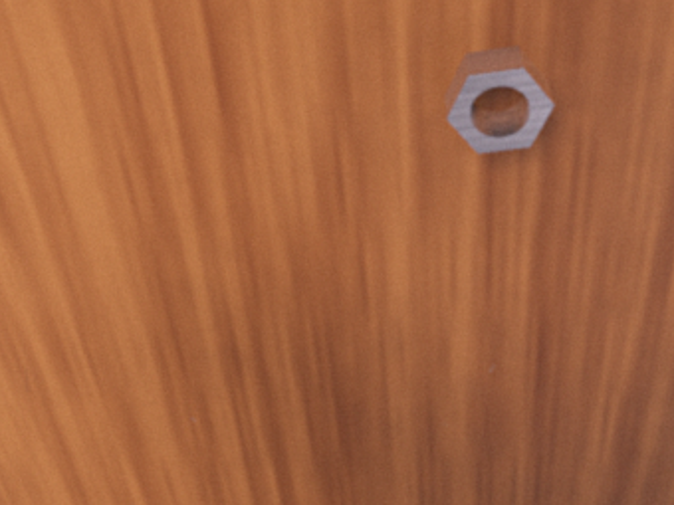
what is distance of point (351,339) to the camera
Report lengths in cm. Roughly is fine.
Point (351,339) sits about 21 cm away.

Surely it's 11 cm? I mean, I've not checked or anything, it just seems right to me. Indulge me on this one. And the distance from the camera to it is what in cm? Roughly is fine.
About 21 cm from the camera.

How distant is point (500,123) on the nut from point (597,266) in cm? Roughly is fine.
That's roughly 4 cm.

